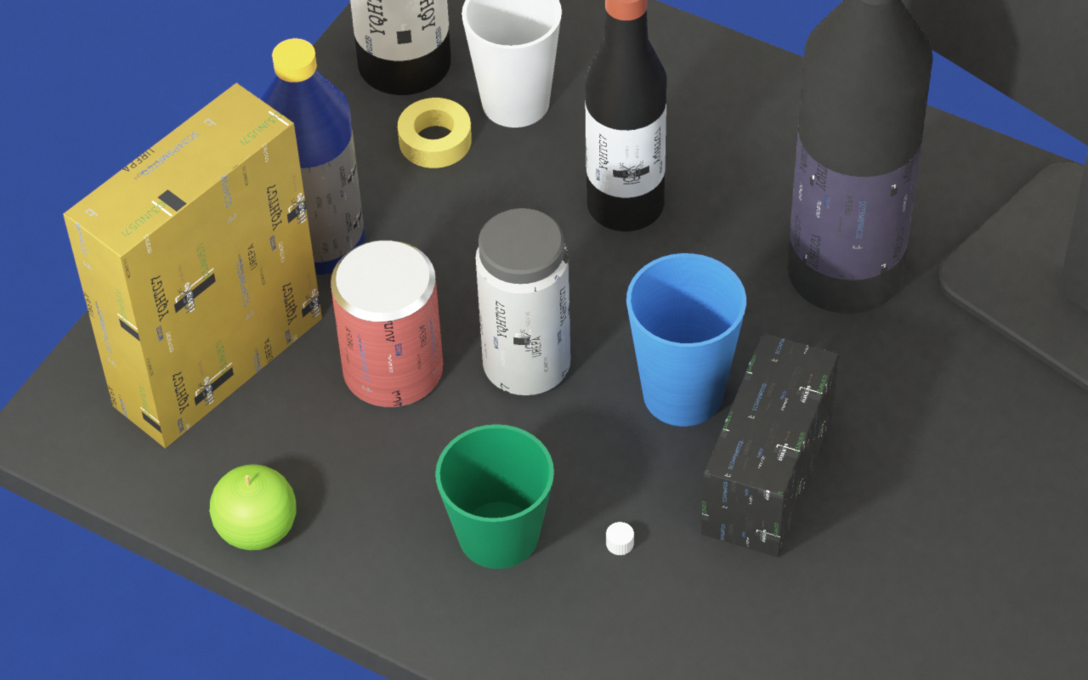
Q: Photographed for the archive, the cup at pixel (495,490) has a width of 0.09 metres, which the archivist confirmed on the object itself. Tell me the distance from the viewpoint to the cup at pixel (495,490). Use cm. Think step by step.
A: Actual size = 9.0 cm (as stated)
Endpoints: (436, 481), (545, 508)
Size in the image = √((545 - 436)² + (508 - 481)²) = 112 px
Focal length ≈ 2630 px
Distance = focal length × actual size / size in the image = 2630 × 9.0 / 112 = 211.3 cm
